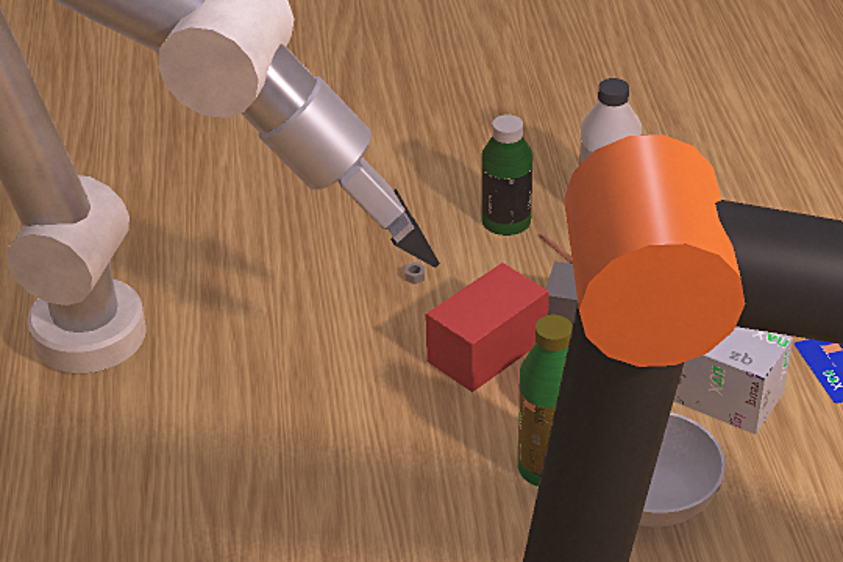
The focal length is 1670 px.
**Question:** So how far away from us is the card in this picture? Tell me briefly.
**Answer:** 1.56 m from the camera.

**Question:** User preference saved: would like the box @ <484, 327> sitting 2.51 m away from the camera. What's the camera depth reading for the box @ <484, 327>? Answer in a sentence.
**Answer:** That's 1.52 m.

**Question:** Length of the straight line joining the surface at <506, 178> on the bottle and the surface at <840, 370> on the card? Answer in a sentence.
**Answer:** That's roughly 0.38 m.

